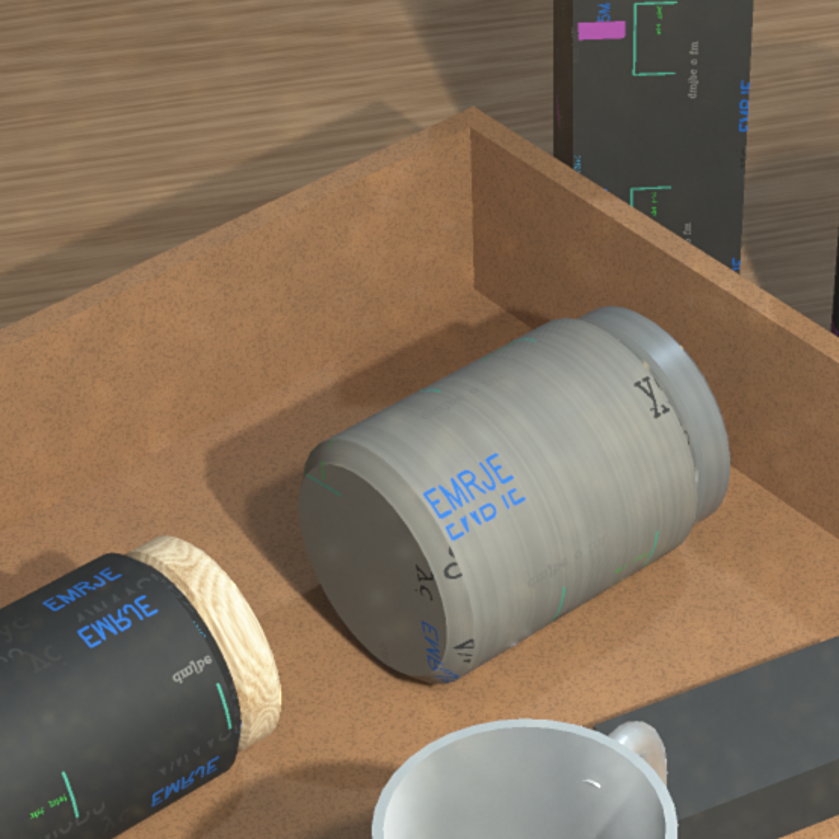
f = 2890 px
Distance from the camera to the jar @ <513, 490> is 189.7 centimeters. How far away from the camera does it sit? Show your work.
Distance ≈ 189.7 cm, as given
There's nothing to calculate: the depth is 189.7 cm.
